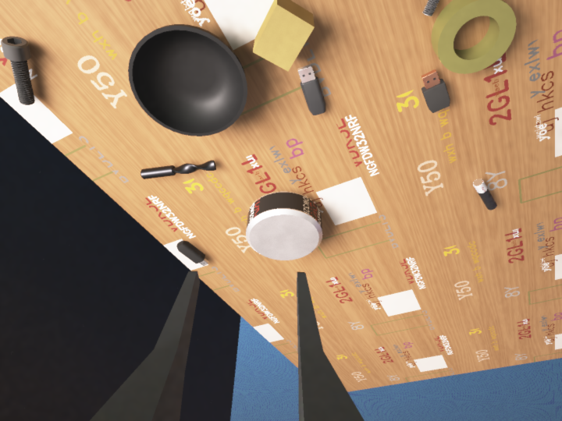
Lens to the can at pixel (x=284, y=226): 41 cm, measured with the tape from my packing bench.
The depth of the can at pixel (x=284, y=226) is 41 cm.
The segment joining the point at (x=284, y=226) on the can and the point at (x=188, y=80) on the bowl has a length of 17.3 cm.
